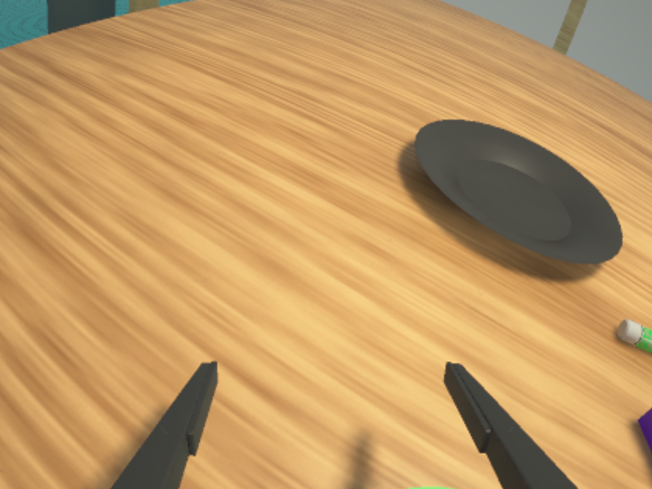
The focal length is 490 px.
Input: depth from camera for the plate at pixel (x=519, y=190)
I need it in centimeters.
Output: 29.6 cm or so.
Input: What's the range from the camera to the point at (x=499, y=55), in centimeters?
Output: Depth: 58.9 cm.
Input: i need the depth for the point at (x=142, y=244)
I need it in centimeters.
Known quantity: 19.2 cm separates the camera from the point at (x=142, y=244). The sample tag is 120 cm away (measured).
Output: The stated value is 19.2 cm.
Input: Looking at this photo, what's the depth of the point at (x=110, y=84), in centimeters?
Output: Depth: 29.4 cm.
